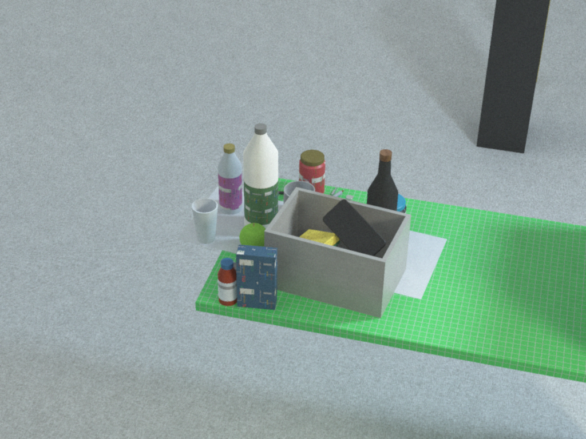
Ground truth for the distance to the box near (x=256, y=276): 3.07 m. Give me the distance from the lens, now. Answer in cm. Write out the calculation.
Depth = 307.0 cm (as stated)
No estimate is needed, so the answer is 307.0 cm.
